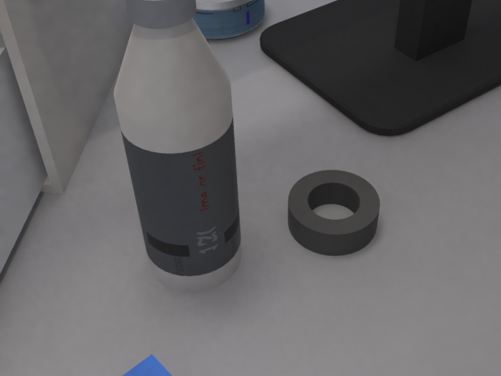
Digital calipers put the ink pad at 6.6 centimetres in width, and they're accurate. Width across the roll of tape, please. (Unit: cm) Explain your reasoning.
Distance from the camera ≈ 40.9 cm
Edge pixels: (288, 211), (378, 214)
Size in the image = sqrt((378 - 288)^2 + (214 - 211)^2) = 90 px
Focal length ≈ 680 px
Actual size = distance from the camera * size in the image / focal length = 40.9 * 90 / 680 = 5.4 cm
